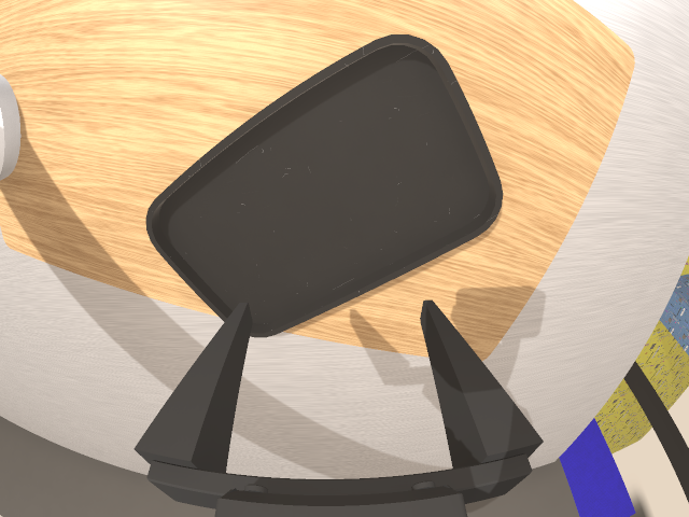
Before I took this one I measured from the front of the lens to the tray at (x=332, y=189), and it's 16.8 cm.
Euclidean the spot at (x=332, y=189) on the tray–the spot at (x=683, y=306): 227.3 cm
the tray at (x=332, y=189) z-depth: 16.8 cm
